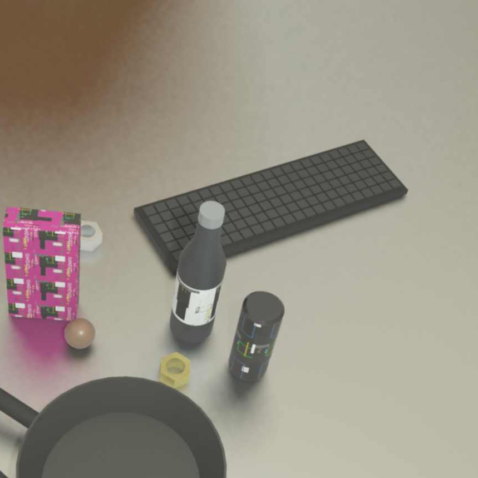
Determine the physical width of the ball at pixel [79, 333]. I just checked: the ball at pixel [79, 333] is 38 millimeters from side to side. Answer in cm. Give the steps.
Physical span ~ 3.8 cm (as stated)
No estimate is needed, so the answer is 3.8 cm.
